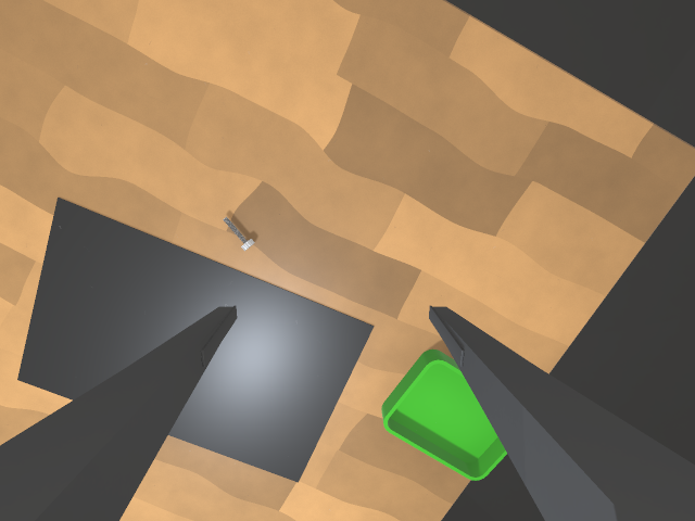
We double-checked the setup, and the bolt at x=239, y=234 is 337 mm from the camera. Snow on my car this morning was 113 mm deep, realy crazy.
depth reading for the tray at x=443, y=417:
386 mm.
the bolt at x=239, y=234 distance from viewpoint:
337 mm.
